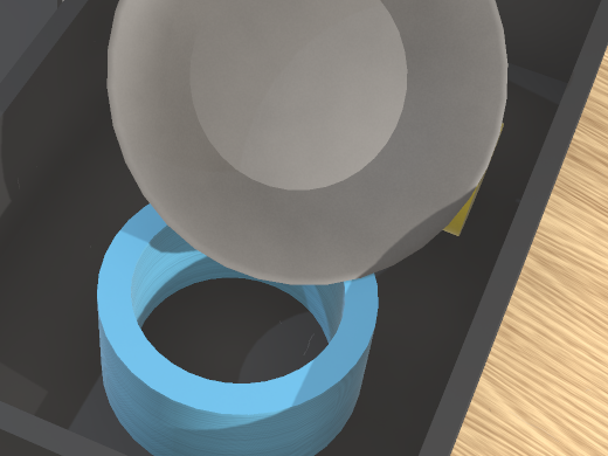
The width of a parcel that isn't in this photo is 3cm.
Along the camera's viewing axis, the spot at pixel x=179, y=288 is 53.8cm out.
